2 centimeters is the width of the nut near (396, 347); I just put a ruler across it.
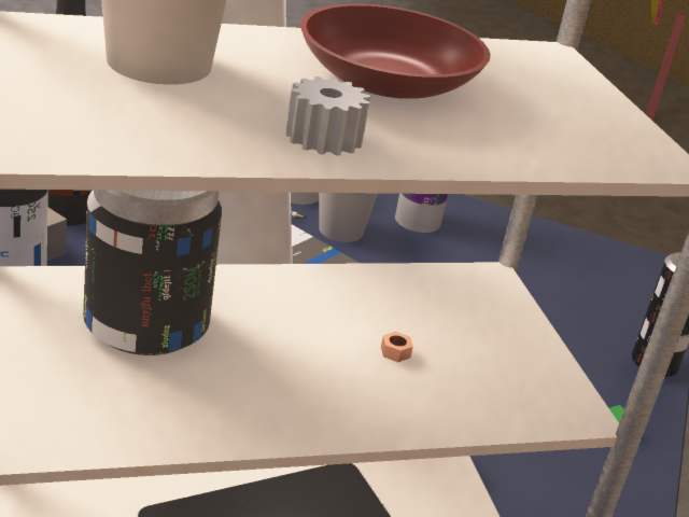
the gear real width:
4 centimeters
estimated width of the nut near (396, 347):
2 centimeters
